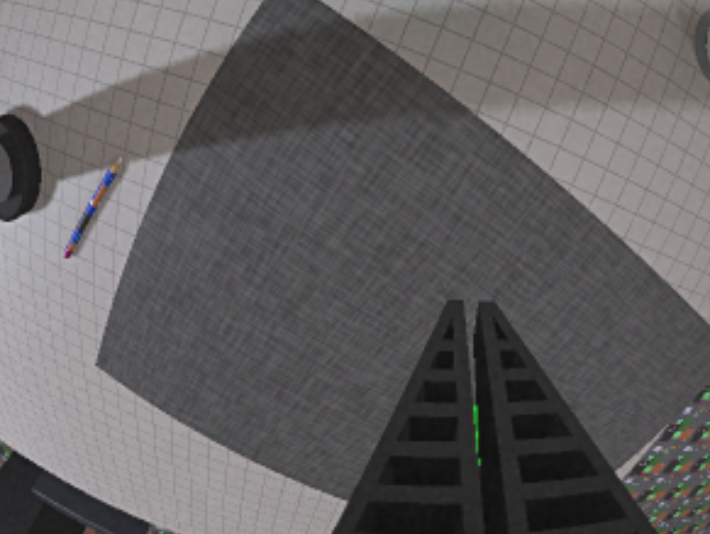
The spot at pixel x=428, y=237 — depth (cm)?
About 28.3 centimetres.

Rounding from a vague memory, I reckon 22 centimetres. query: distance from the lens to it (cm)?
About 28.3 centimetres.

